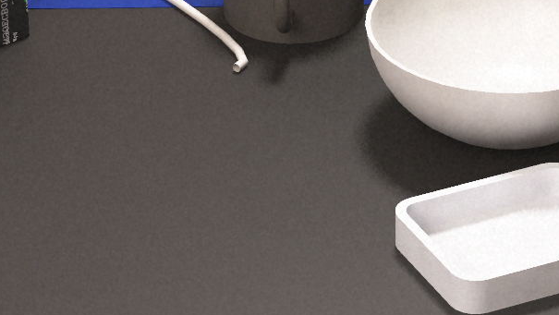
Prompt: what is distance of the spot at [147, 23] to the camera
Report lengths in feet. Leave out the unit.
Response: 8

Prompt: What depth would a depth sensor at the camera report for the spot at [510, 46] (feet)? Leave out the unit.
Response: 7.8

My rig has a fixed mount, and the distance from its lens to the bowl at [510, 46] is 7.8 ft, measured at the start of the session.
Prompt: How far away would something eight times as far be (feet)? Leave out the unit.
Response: 62.4

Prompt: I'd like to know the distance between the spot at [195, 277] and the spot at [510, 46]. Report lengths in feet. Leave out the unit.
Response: 1

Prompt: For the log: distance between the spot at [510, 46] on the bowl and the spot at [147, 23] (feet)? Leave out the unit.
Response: 0.8

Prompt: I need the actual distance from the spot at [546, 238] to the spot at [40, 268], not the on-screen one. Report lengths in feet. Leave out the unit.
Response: 1

